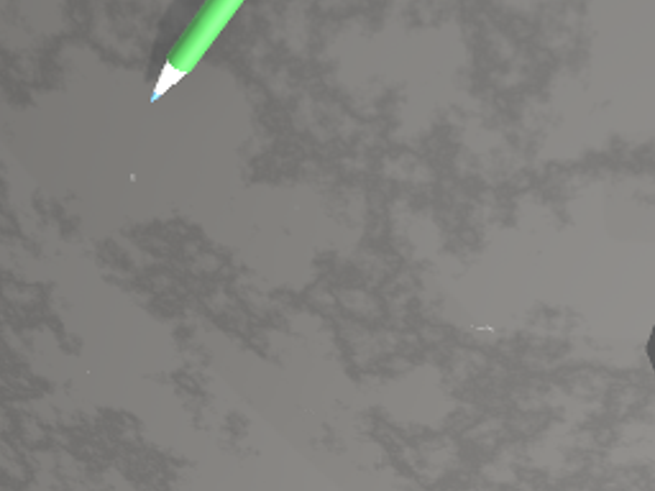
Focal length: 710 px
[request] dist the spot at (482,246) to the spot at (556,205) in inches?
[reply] ~1 in
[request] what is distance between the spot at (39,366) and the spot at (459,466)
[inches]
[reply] ~6.8 in
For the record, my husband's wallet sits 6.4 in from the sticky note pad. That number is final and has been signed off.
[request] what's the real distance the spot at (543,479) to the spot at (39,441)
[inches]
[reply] ~8.5 in
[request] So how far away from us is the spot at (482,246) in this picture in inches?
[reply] ~8.2 in
